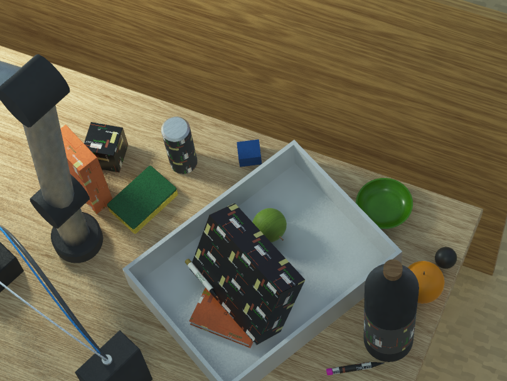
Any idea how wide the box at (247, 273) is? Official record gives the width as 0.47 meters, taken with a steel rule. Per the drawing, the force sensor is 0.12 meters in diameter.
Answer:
0.47 meters
